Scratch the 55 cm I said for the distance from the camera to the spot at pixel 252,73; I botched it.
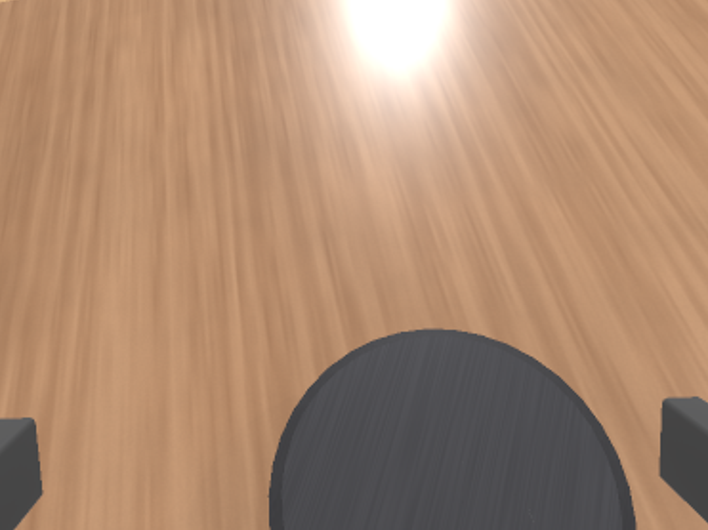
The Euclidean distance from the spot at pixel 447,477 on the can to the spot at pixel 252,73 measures 21 cm.
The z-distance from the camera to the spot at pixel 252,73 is 28 cm.
